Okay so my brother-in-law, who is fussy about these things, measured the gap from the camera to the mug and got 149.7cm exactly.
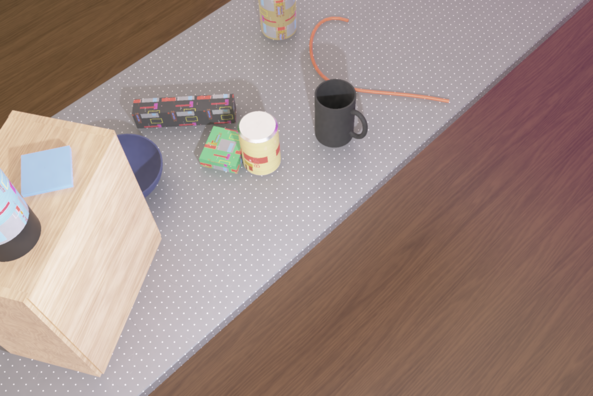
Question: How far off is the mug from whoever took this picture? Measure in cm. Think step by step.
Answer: Depth ≈ 149.7 cm (from the question)
Answer: 149.7 cm
